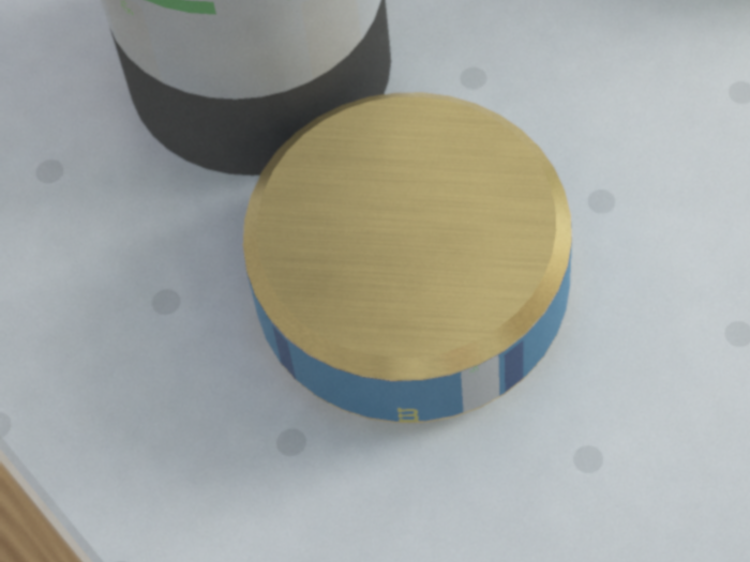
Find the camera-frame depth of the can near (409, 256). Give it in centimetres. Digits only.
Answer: 52.6
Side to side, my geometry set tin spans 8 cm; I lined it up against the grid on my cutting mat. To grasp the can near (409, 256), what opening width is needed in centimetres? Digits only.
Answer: 8.3
